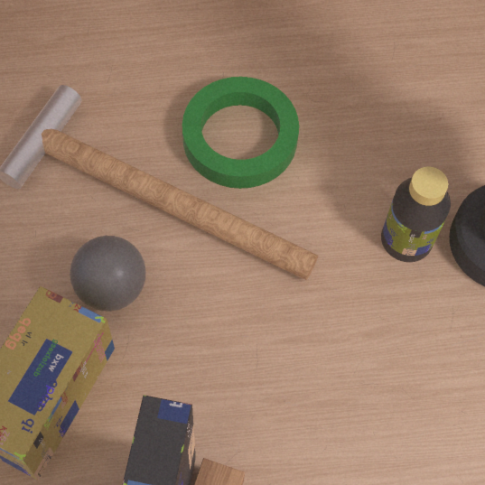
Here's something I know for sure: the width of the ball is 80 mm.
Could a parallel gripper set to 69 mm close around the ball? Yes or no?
No

